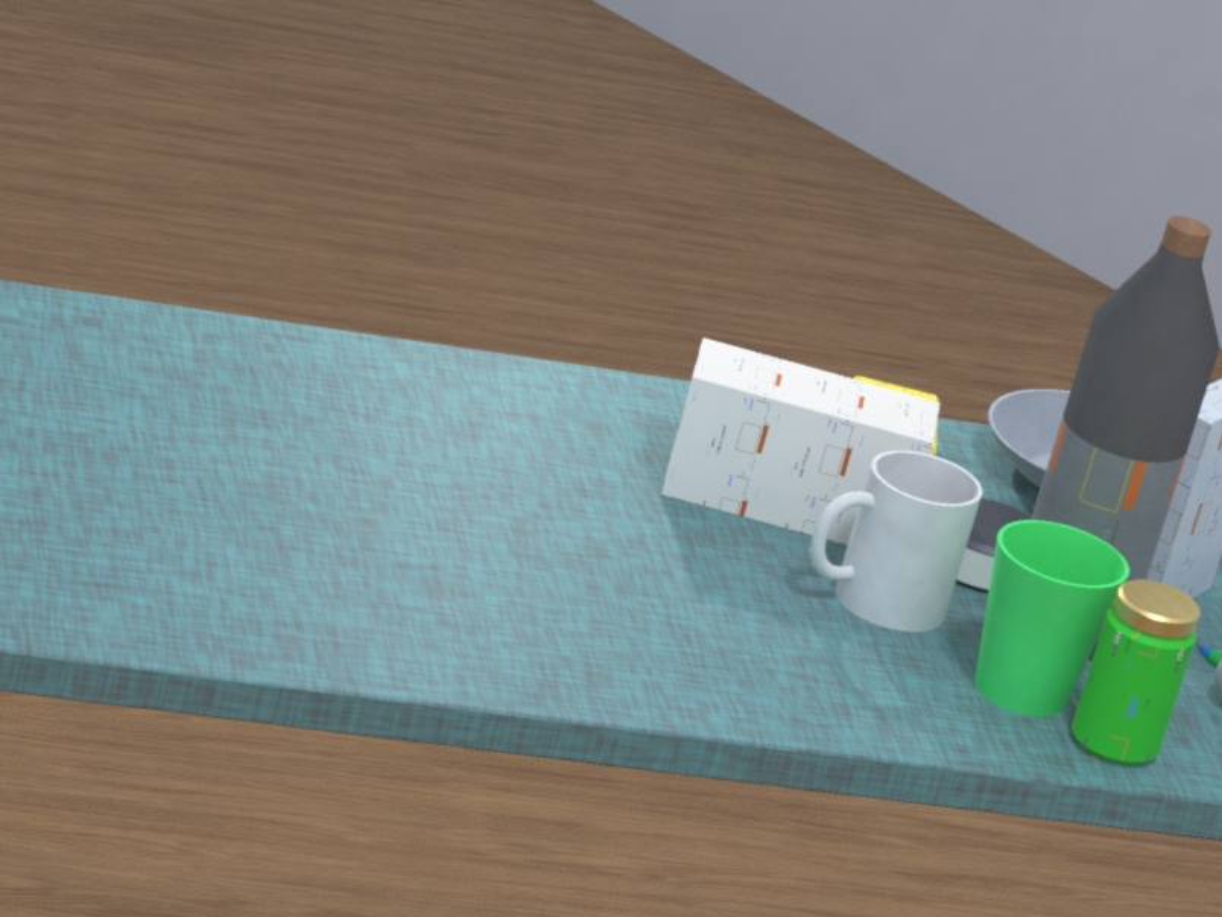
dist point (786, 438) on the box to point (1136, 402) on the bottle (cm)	27
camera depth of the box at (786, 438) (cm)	373
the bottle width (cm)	9
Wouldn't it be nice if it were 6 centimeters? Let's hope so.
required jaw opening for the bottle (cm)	9
